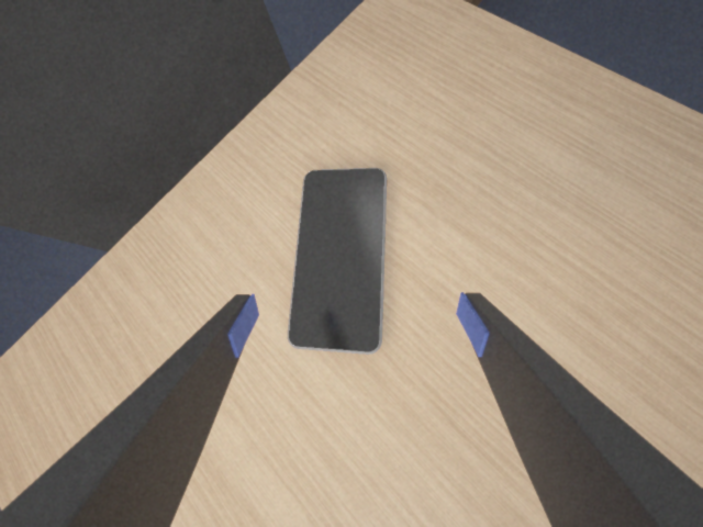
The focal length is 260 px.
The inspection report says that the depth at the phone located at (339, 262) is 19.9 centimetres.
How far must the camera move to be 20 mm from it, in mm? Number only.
179
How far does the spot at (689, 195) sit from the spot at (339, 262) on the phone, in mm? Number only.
250
